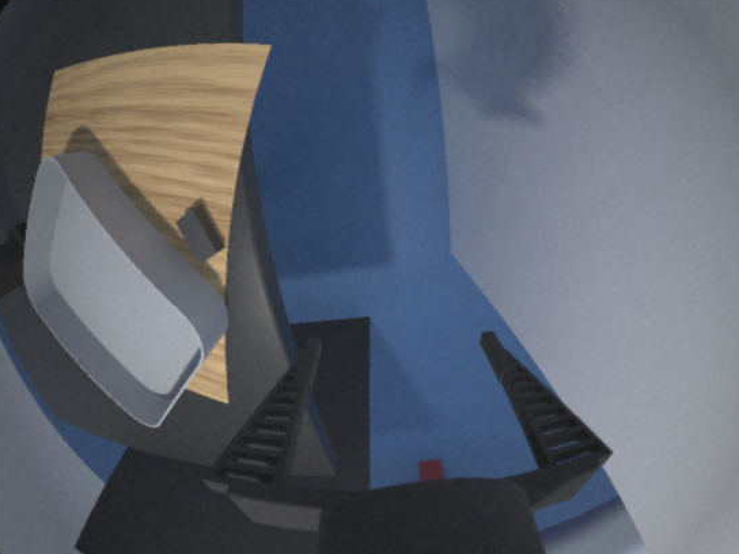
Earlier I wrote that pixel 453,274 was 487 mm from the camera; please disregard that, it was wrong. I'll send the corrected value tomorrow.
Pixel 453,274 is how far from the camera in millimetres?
~1081 mm
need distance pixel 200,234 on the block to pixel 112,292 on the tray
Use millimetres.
~143 mm
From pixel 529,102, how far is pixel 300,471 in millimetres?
~612 mm
